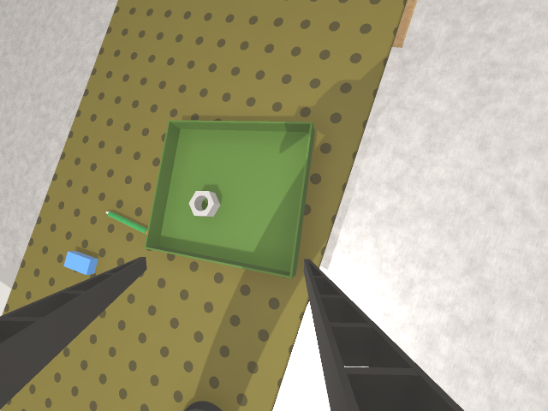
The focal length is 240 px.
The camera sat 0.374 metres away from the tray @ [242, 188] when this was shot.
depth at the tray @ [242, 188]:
0.374 metres
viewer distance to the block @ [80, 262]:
0.431 metres
